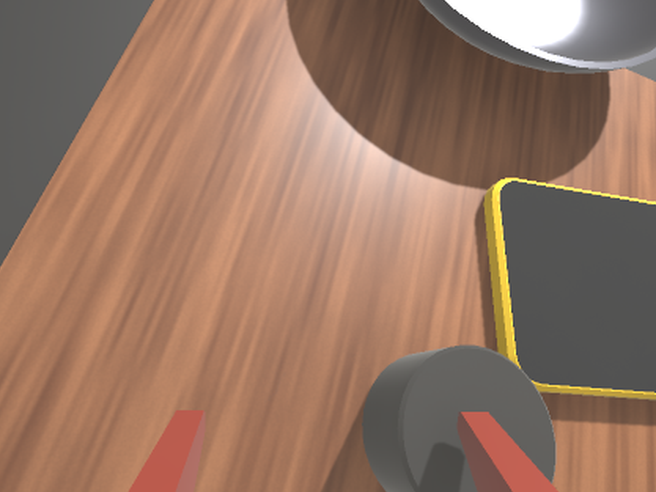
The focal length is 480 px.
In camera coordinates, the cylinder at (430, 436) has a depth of 127 millimeters.
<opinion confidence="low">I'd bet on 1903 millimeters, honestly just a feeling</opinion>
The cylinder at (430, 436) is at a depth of 127 millimeters.
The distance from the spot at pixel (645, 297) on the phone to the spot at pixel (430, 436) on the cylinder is 111 millimeters.
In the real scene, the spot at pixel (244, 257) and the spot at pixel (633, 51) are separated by 178 millimeters, point to point.
